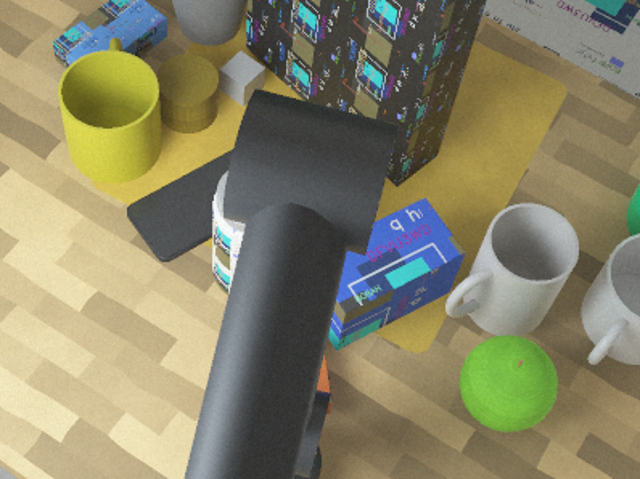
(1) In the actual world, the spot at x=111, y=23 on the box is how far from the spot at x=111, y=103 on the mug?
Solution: 83 mm
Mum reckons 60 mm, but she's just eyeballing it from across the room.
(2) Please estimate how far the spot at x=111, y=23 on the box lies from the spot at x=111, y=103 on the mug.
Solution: 83 mm
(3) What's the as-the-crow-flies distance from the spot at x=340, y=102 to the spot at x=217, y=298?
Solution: 220 mm
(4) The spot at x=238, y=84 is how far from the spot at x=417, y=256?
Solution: 263 mm
